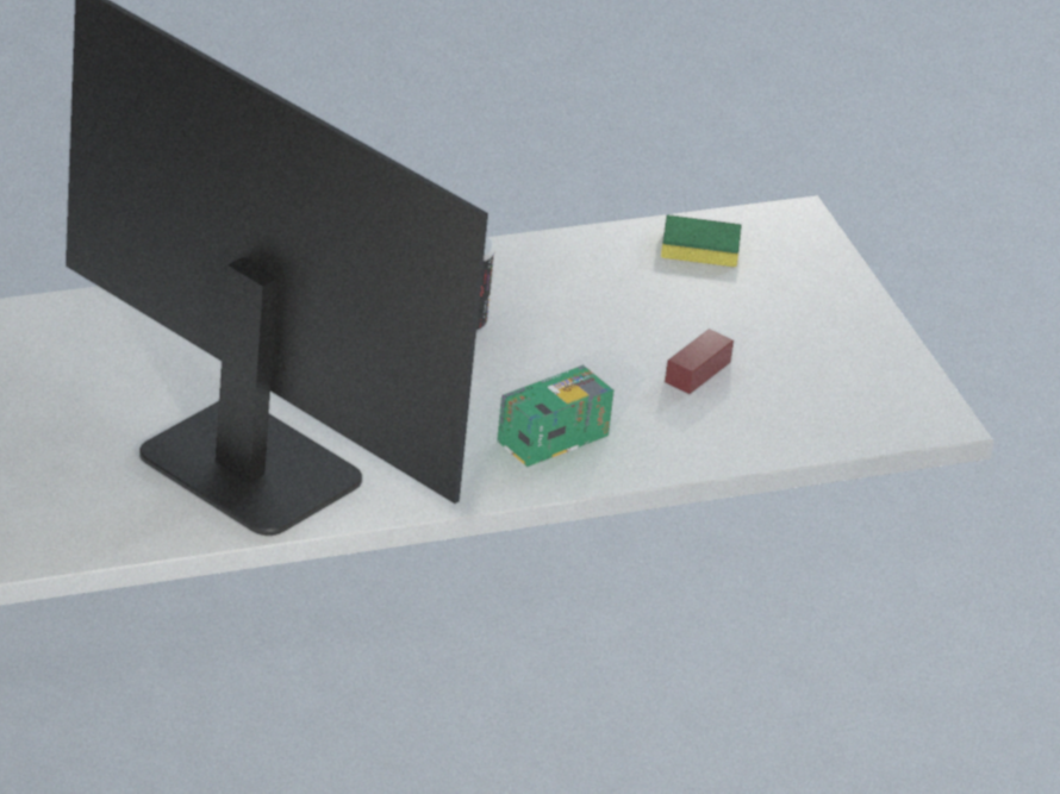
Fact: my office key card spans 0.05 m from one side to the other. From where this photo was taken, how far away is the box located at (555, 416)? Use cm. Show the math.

Physical span ~ 8.7 cm
Edge pixels: (542, 380), (569, 450)
Apparent span = sqrt((569 - 542)**2 + (450 - 380)**2) = 75 px
Focal length ~ 4460 px
Distance = focal length * physical span / apparent span = 4460 * 8.7 / 75 = 517.4 cm
